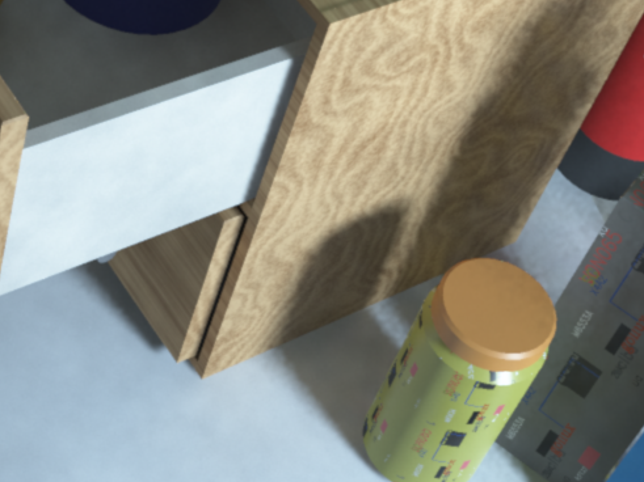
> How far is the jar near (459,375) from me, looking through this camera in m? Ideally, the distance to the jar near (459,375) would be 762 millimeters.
Close to 0.828 m.
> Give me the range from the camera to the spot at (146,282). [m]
It's 0.915 m away.
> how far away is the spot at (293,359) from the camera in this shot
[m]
I'd estimate 0.949 m.
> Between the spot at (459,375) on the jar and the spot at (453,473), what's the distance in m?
0.088 m or so.
